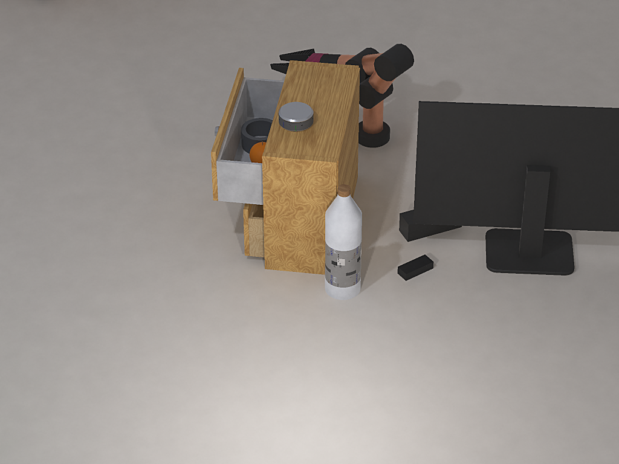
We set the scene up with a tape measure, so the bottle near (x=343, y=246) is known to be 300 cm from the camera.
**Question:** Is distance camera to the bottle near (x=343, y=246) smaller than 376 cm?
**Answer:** Yes

